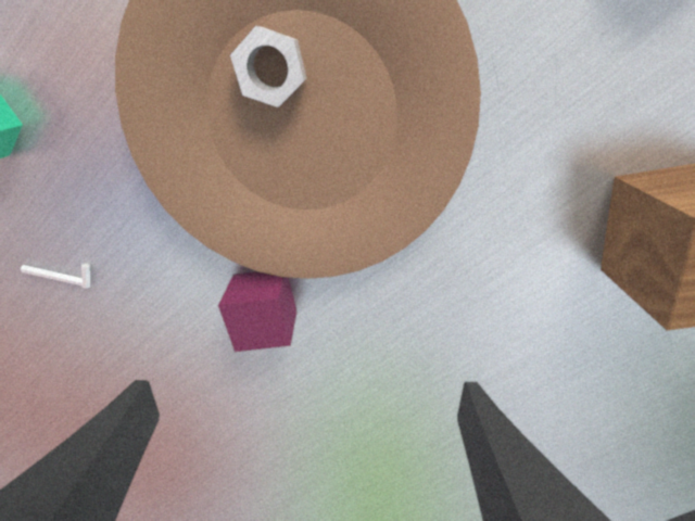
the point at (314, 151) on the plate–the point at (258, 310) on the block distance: 0.08 meters
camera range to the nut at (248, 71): 0.16 meters
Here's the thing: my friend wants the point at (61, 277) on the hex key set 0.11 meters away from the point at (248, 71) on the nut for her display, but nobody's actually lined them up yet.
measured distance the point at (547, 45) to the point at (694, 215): 0.09 meters
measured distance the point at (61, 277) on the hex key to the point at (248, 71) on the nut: 0.16 meters
